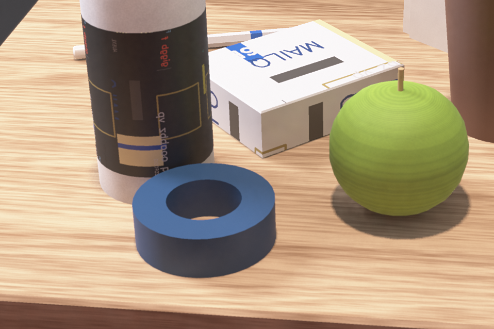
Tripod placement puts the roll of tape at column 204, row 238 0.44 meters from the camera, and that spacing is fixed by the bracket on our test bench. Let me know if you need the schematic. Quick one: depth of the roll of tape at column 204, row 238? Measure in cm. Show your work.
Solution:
Depth ≈ 44.0 cm (as stated)
Answer: 44.0 cm
